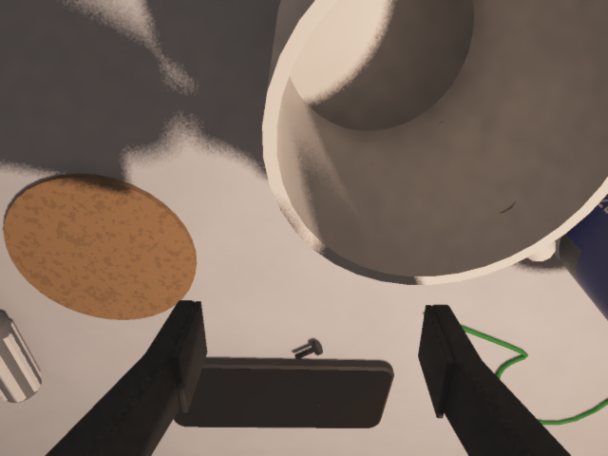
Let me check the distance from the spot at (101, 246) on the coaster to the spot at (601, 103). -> 22cm
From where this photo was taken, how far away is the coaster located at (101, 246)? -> 23cm
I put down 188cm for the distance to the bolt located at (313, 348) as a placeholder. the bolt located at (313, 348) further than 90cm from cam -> no
